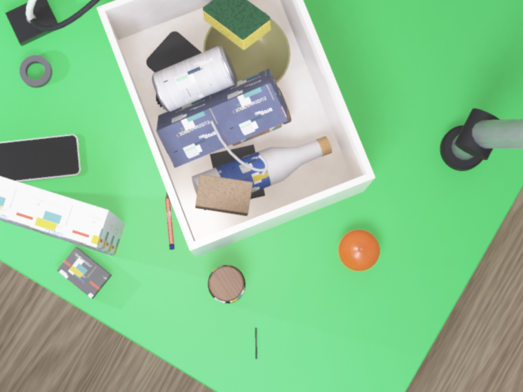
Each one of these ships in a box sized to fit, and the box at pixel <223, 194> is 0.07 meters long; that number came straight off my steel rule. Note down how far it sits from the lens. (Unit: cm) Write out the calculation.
True size = 7.0 cm (as stated)
Endpoints: (197, 191), (249, 199)
Size in the image = sqrt((249 - 197)**2 + (199 - 191)**2) = 53 px
Focal length ~ 1360 px
Depth = focal length * true size / size in the image = 1360 * 7.0 / 53 = 179.6 cm
